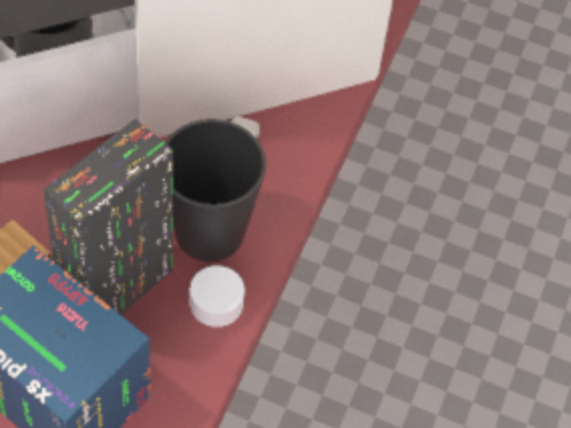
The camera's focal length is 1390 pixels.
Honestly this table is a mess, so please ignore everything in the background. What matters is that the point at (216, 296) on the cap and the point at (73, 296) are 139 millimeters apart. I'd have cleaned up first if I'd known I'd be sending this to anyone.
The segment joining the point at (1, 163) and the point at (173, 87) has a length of 168 millimeters.
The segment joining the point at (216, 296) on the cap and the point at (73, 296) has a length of 139 millimeters.
